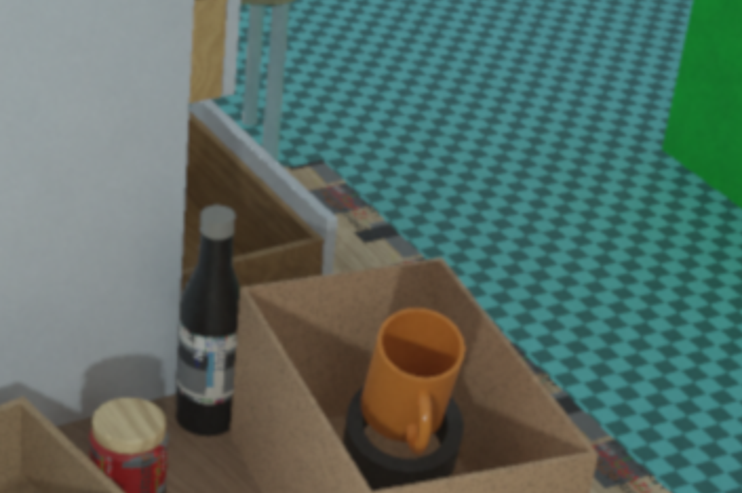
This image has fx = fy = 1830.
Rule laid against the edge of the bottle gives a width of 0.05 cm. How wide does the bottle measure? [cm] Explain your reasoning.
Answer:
0.05 cm can't be right, so I'll go by the picture.
Distance ≈ 168.4 cm
Opposite edges: (179, 319), (236, 322)
Size in pixels = √((236 - 179)² + (322 - 319)²) = 57 px
Physical size = distance · size in pixels / focal length = 168.4 · 57 / 1830 = 5.2 cm
